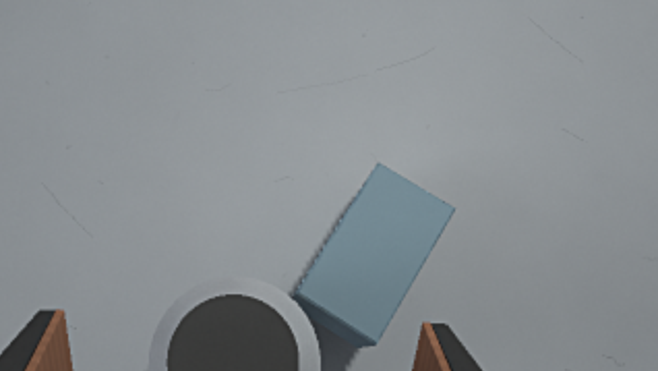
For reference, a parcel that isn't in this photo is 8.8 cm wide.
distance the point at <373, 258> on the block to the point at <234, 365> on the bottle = 9.8 cm
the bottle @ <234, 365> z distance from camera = 12.6 cm
